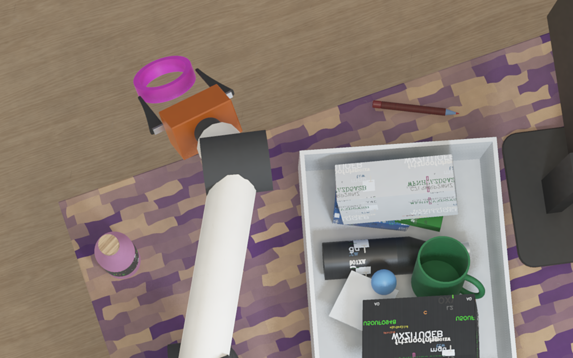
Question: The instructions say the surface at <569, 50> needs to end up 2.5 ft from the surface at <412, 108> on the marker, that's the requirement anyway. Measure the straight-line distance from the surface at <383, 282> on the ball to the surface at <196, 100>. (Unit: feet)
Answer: ~1.3 ft

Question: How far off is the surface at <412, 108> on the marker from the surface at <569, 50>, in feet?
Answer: Straight line: 1.1 ft.

